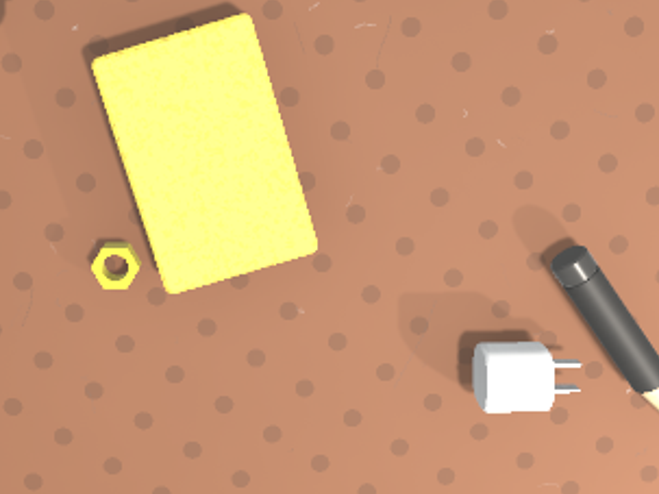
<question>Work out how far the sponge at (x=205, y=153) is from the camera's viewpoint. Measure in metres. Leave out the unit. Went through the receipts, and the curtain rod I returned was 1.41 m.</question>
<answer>0.39</answer>
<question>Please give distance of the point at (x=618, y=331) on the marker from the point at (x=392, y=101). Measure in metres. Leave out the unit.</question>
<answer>0.15</answer>
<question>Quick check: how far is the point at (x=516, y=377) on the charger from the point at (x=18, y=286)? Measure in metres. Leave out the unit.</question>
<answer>0.24</answer>
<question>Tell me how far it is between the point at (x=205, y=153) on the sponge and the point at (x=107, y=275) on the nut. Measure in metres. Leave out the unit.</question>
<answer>0.08</answer>
